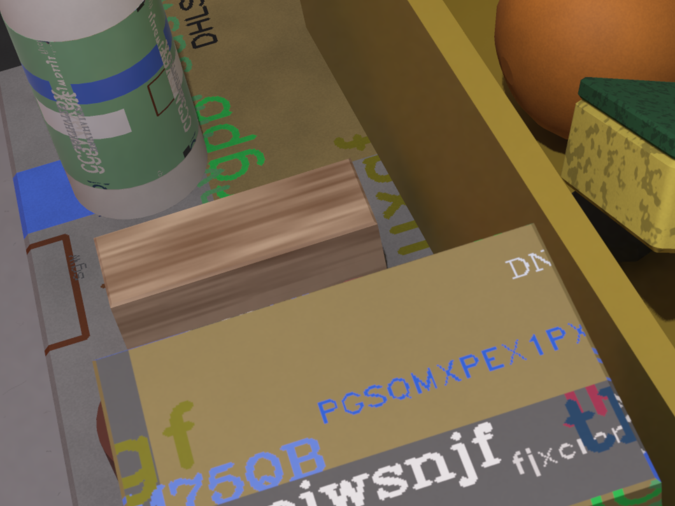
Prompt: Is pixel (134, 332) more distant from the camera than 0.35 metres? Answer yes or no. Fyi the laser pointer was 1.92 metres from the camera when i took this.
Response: yes

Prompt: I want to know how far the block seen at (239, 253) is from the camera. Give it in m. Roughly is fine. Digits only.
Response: 0.51

